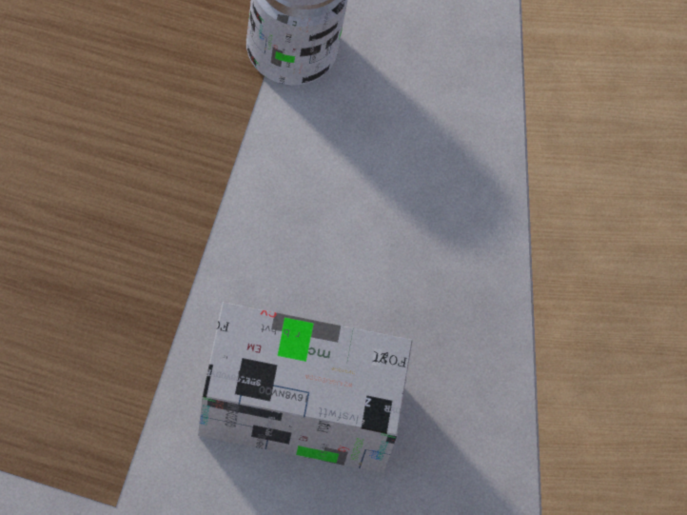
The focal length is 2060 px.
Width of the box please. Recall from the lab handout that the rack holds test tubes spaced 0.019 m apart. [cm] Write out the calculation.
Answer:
Depth ≈ 127.4 cm
Edge pixels: (208, 368), (401, 407)
Span in the image = √((401 − 208)² + (407 − 368)²) = 197 px
Physical span = depth × span in the image ÷ focal length = 127.4 × 197 ÷ 2060 = 12.2 cm
